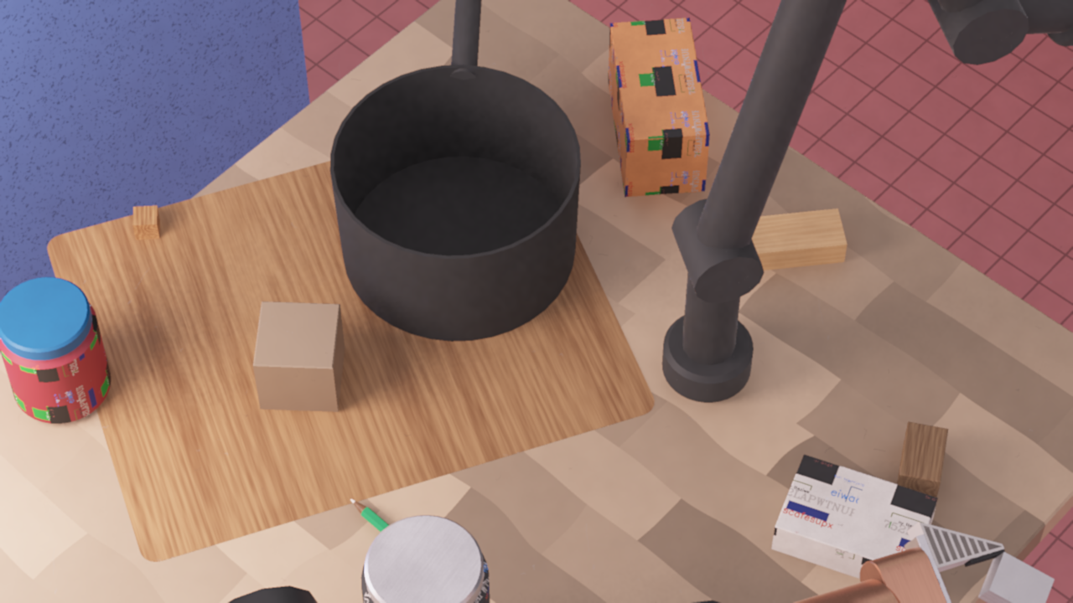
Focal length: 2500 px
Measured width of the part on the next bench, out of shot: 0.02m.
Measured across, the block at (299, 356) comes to 0.07m.
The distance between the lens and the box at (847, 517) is 1.89m.
